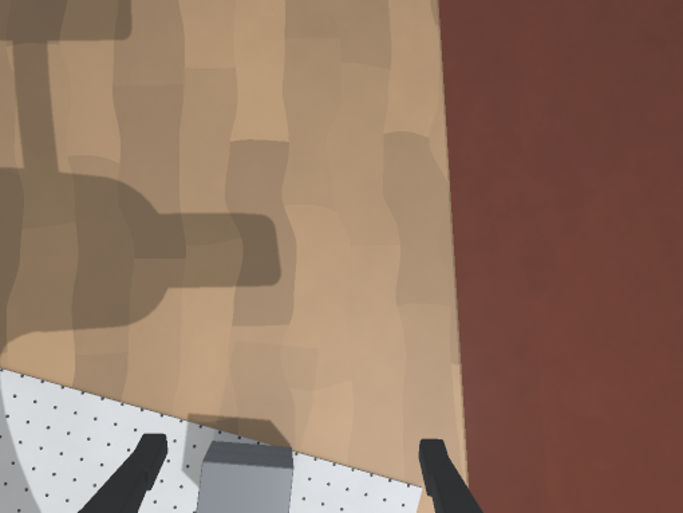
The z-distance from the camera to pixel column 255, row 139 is 323 mm.
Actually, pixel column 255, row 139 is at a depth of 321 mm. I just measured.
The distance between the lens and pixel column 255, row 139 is 321 mm.
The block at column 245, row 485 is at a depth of 260 mm.
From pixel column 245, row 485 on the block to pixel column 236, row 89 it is 232 mm.
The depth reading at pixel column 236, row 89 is 323 mm.
